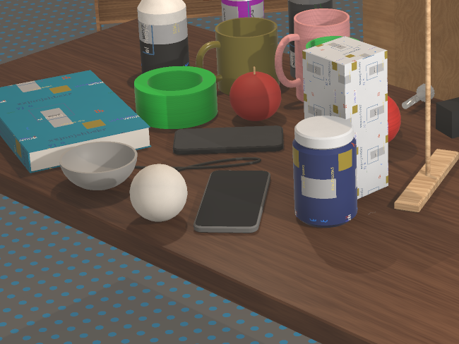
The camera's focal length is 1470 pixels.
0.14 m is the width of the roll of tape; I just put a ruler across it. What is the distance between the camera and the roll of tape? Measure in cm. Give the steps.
True size ≈ 14.0 cm, as given
Opposite edges: (135, 99), (216, 95)
Apparent size = √((216 − 135)² + (99 − 95)²) = 81 px
Depth = focal length × true size ÷ apparent size = 1470 × 14.0 ÷ 81 = 254.1 cm
